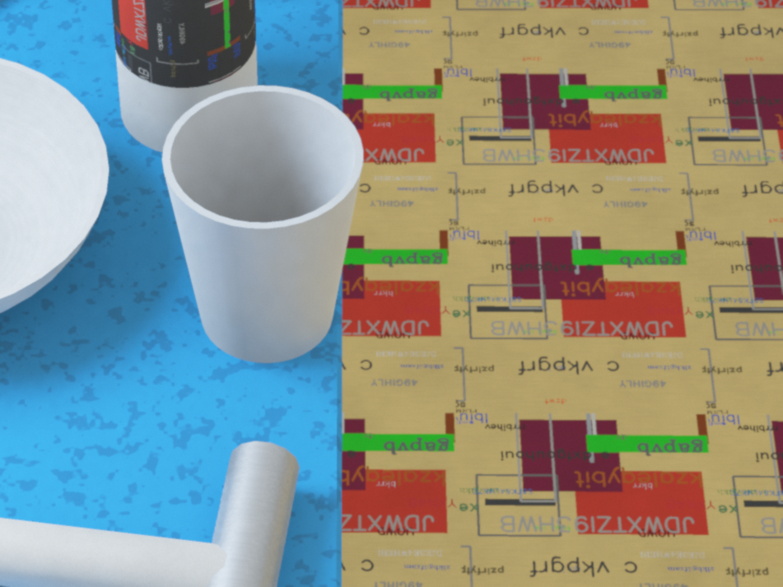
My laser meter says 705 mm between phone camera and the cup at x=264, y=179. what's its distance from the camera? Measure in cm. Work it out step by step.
Depth = 70.5 cm, as given
There's nothing to calculate: the depth is 70.5 cm.
